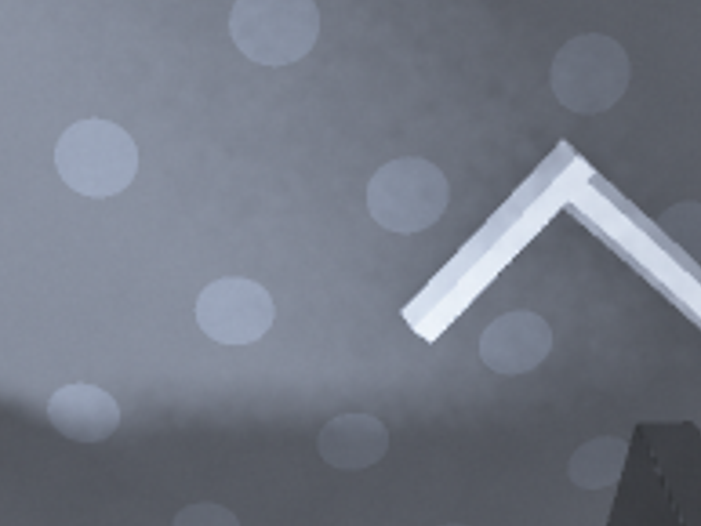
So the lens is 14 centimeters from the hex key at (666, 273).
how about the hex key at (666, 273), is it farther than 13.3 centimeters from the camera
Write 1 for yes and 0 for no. 1
